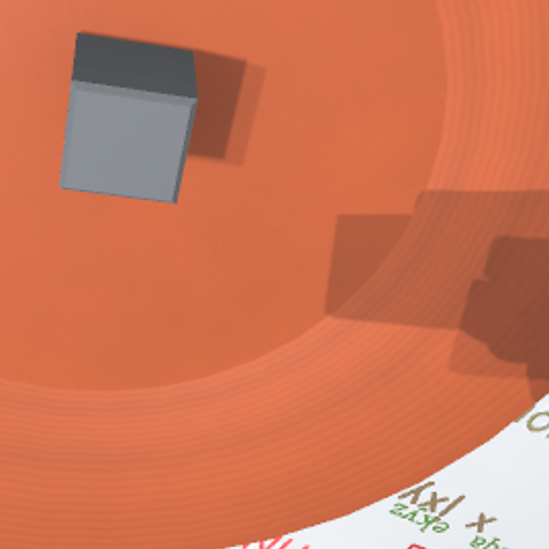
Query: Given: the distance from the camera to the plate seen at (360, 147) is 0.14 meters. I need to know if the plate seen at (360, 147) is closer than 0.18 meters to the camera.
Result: Yes
